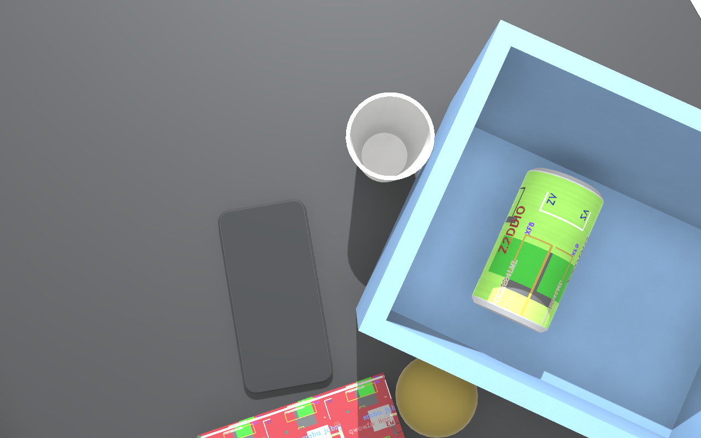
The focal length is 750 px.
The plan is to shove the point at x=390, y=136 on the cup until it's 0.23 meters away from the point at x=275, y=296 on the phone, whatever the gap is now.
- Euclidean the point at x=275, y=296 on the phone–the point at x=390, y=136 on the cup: 0.171 meters
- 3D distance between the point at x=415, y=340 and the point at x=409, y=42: 0.327 meters
